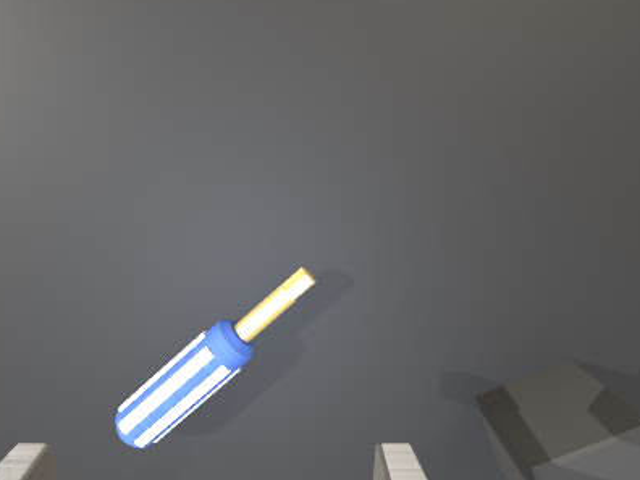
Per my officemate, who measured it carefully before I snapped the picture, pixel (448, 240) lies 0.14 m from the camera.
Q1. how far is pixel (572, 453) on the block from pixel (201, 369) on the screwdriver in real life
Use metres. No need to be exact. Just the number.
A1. 0.11

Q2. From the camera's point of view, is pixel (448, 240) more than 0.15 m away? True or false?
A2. False.

